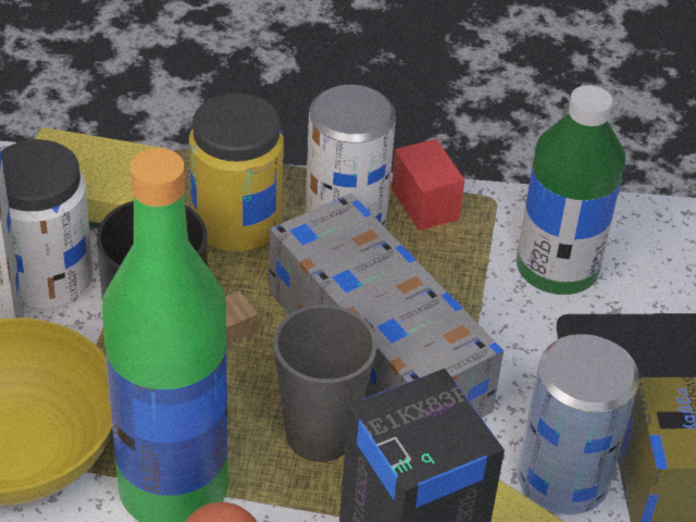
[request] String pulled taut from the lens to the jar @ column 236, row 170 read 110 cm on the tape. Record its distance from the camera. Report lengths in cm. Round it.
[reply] 110 cm
